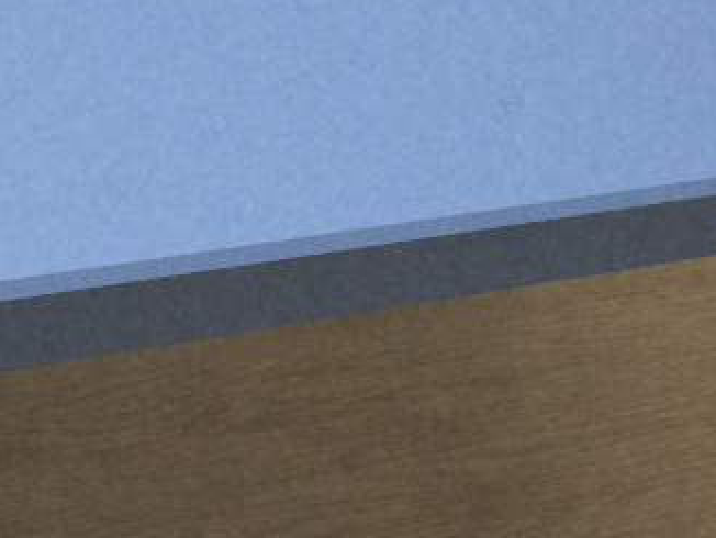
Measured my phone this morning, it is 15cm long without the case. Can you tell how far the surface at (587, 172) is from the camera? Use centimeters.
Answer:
19.8
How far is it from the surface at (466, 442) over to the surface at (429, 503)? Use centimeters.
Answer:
7.1
